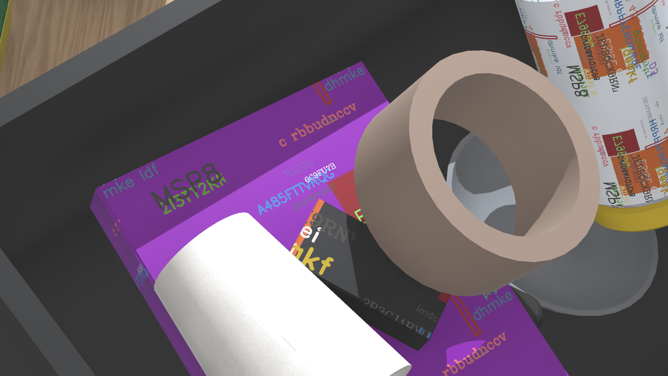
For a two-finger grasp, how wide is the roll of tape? 10.9 centimeters.
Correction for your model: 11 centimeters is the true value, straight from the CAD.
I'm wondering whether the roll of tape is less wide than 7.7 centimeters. No.
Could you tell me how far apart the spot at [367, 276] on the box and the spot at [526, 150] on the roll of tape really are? 10 centimeters.
